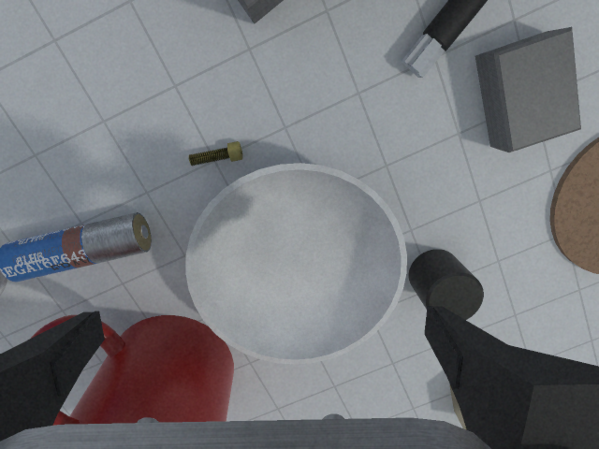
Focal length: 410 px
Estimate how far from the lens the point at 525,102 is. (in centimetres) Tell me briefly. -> Somewhere near 18.6 cm.
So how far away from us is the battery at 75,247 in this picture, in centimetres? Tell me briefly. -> Roughly 20.1 cm from the viewpoint.
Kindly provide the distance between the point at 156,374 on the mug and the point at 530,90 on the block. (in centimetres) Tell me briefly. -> It's about 21.5 cm.
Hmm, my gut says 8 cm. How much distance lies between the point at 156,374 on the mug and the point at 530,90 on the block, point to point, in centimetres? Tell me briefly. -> It comes to 21.5 cm.
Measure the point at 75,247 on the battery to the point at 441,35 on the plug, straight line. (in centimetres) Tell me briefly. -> That's roughly 19.9 cm.
